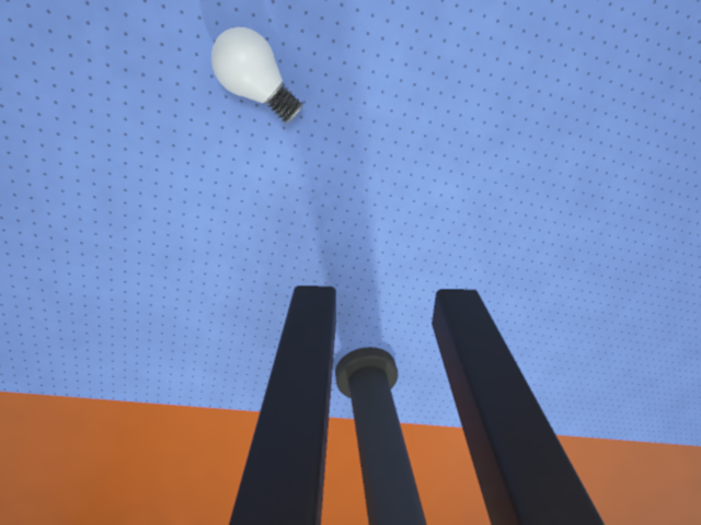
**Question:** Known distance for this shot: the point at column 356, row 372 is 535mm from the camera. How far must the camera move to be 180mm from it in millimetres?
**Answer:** 355mm

